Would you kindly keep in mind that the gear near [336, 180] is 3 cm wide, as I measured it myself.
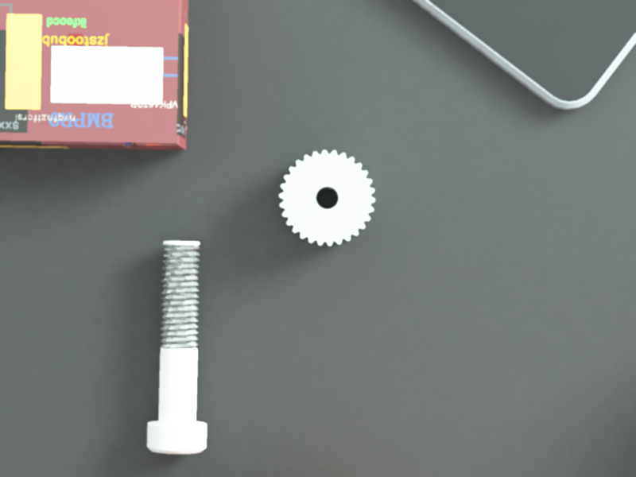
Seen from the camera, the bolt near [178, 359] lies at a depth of 58 cm.
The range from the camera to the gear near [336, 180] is 58 cm.
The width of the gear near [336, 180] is 3 cm.
